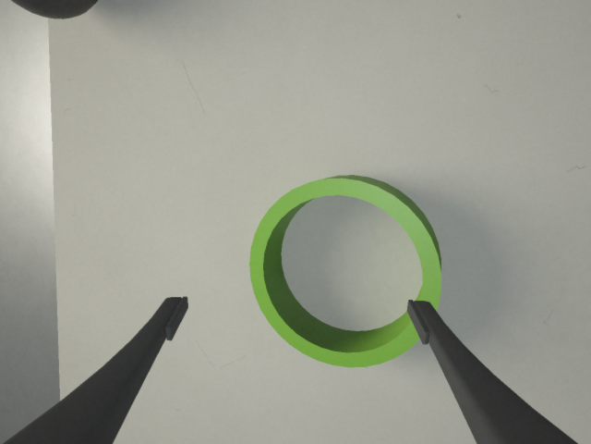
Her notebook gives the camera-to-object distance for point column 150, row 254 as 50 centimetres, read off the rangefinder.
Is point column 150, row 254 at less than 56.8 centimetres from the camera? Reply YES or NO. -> YES
